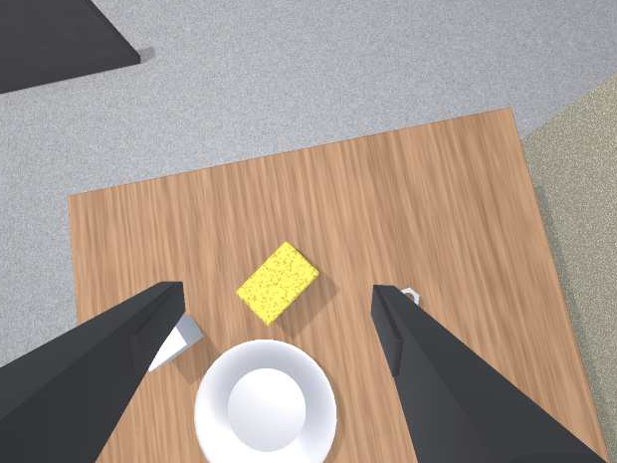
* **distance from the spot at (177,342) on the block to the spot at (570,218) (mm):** 617
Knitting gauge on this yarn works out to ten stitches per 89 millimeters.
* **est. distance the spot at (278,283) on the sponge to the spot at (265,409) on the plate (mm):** 160
